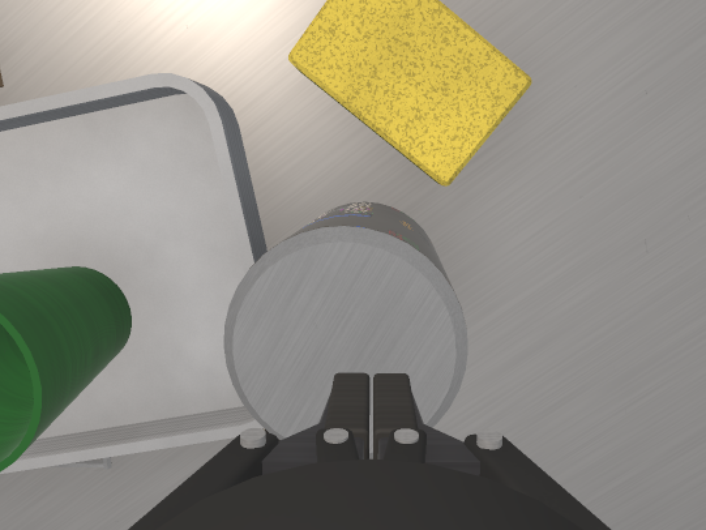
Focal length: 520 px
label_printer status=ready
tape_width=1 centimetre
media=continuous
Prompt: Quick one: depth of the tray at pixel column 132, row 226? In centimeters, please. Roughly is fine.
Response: 26 centimetres or so.

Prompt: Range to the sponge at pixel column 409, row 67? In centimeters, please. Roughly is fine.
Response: Its depth is about 22 centimetres.

